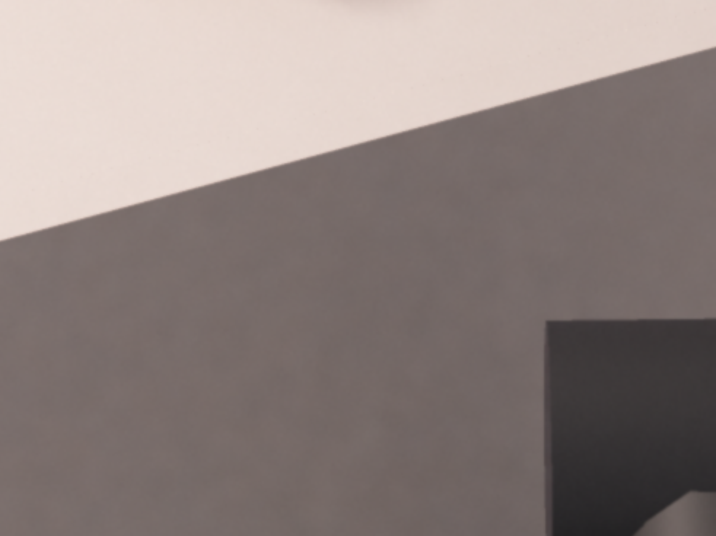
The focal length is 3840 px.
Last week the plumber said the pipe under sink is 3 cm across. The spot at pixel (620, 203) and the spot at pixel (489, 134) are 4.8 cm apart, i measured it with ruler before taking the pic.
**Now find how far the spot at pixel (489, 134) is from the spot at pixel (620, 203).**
No need to estimate: it's 4.8 cm.

